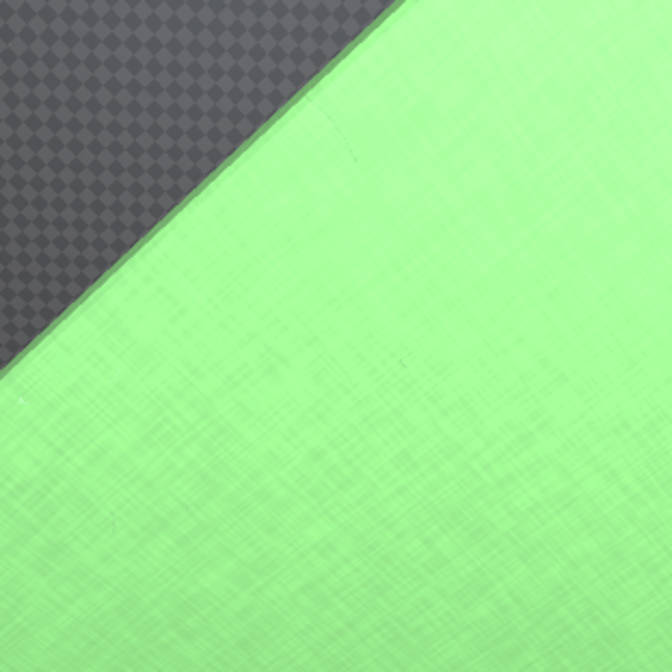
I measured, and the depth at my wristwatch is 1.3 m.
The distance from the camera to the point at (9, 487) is 0.25 m.
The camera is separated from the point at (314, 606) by 0.27 m.
